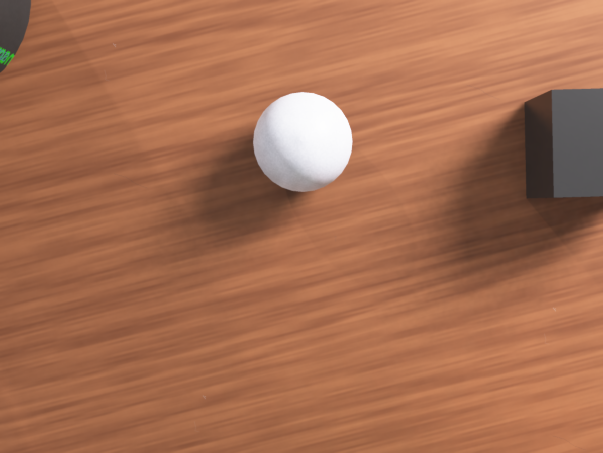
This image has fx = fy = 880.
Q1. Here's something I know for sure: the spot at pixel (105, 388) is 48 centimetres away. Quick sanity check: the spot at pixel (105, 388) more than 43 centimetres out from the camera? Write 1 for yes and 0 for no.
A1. 1

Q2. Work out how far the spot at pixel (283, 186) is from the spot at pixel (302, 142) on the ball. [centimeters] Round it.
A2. 3

